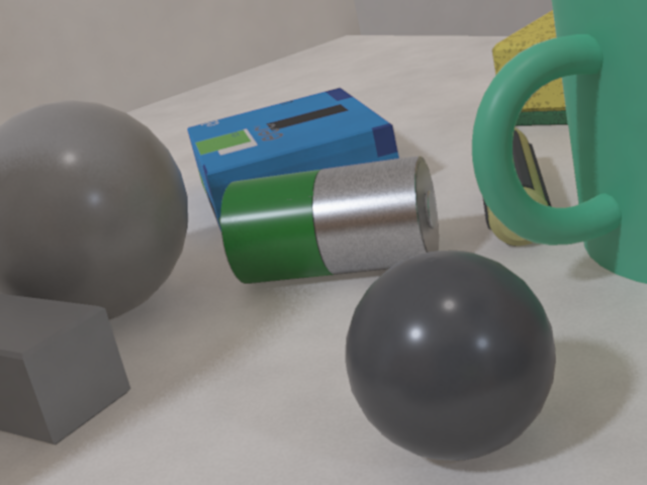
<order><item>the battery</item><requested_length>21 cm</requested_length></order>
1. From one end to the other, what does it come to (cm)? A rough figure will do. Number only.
6
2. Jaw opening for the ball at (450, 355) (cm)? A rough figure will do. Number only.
4
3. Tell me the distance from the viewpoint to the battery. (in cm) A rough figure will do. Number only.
29
